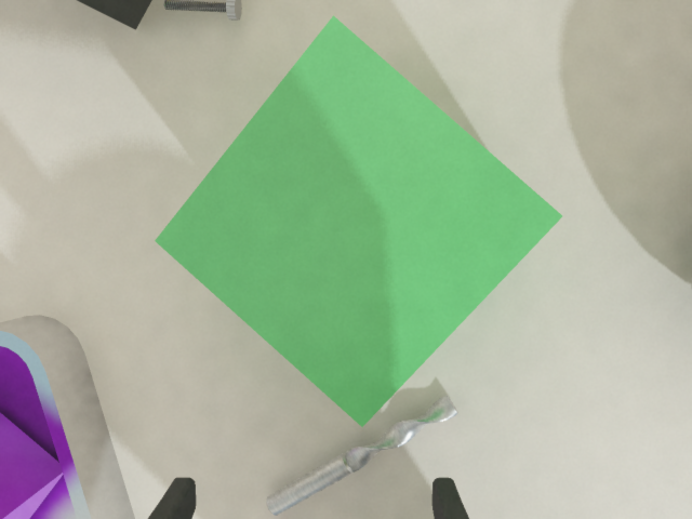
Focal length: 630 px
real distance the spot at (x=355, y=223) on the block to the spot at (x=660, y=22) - 4 inches
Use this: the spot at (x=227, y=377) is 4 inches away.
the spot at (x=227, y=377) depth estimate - 4 inches
